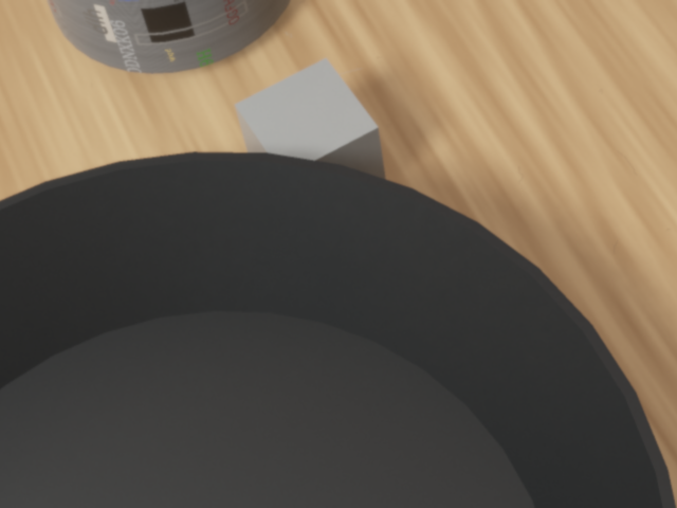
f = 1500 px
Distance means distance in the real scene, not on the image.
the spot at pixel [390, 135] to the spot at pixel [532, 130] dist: 1.7in
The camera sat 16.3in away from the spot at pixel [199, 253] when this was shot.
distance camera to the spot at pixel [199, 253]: 16.3in
